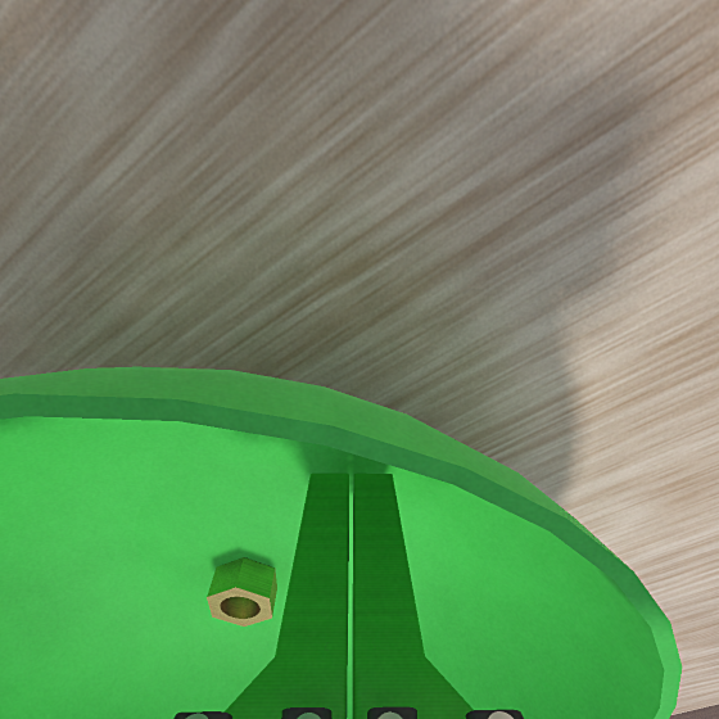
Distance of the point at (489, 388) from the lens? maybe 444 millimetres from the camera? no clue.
approx. 105 millimetres
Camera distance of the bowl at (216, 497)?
approx. 120 millimetres
